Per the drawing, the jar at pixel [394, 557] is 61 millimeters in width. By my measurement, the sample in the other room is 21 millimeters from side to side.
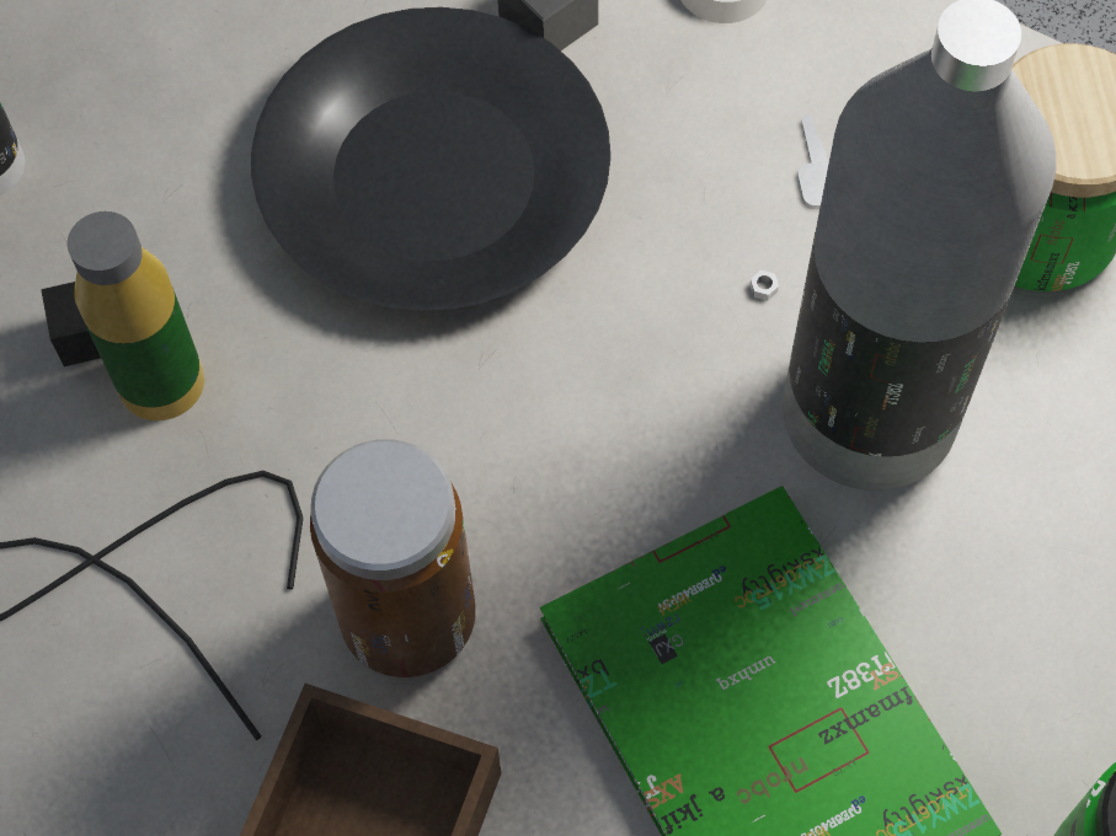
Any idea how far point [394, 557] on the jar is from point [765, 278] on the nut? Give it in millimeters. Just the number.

300

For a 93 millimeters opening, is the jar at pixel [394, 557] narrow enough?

yes

